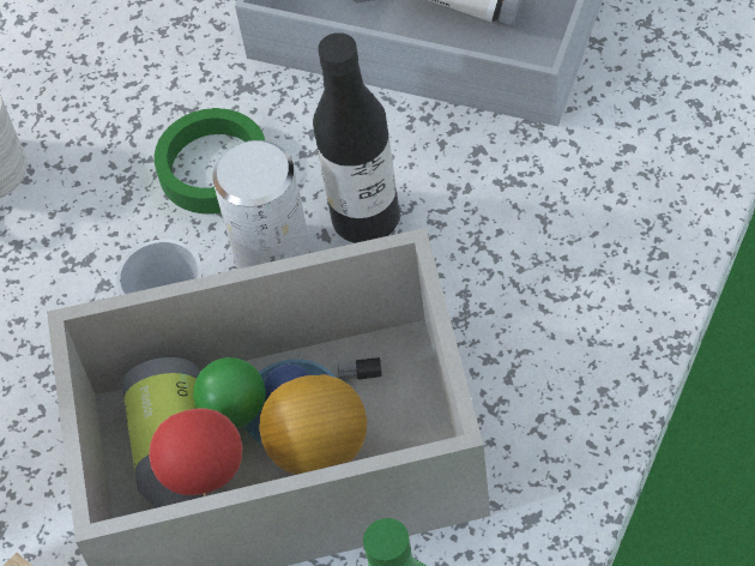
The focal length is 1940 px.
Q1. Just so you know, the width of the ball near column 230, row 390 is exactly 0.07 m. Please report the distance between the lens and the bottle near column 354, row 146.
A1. 2.04 m

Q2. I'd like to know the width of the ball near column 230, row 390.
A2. 0.07 m

